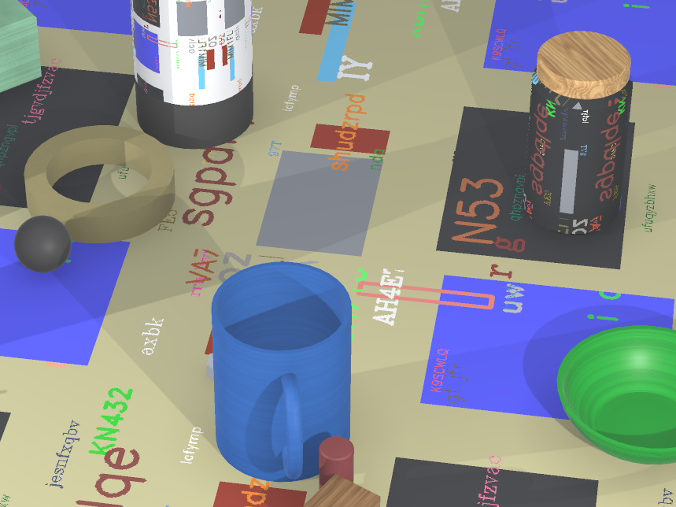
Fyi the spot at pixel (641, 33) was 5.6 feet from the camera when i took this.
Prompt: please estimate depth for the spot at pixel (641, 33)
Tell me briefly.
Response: Depth: 5.6 feet.

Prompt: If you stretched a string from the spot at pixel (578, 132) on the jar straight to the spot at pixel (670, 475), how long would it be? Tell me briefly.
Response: Straight line: 0.7 feet.

